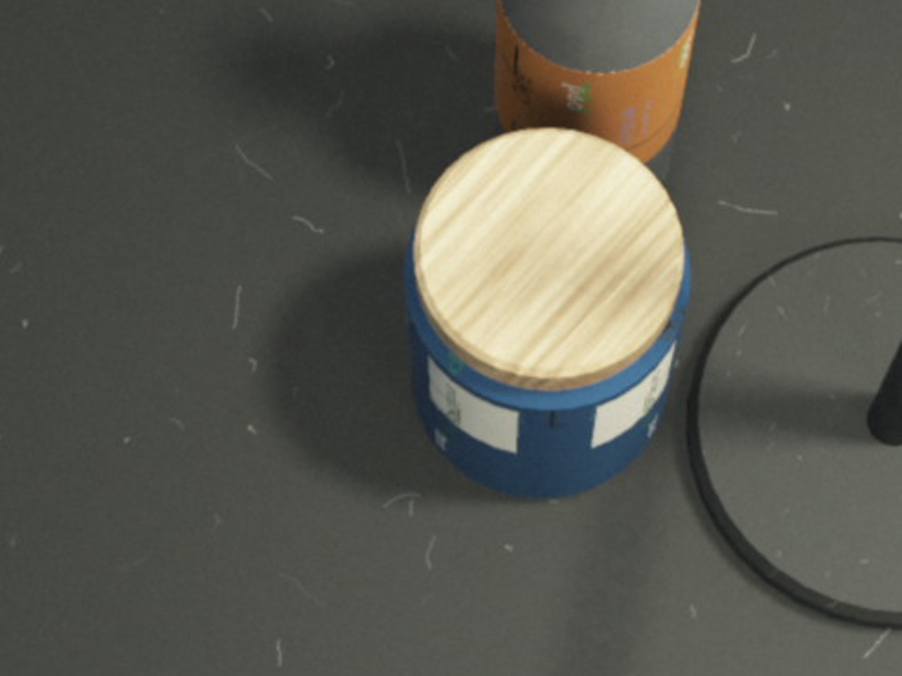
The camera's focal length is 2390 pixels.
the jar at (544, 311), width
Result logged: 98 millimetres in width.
98 millimetres

